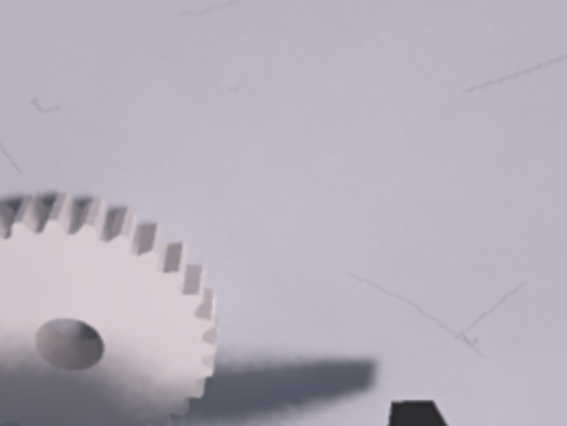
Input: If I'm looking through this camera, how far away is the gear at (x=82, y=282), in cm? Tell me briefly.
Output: The camera is 11.8 centimetres from the gear at (x=82, y=282).
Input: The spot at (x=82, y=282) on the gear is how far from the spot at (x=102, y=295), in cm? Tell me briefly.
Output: Around 0.3 centimetres.
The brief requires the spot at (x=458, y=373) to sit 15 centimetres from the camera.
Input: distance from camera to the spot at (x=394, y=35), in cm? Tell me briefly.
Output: Somewhere near 10.8 centimetres.
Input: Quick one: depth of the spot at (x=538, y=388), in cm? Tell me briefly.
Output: The camera is 14 centimetres from the spot at (x=538, y=388).
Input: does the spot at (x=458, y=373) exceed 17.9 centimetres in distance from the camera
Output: no
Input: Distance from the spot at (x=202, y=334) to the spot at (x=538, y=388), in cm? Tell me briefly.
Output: Close to 5.7 centimetres.
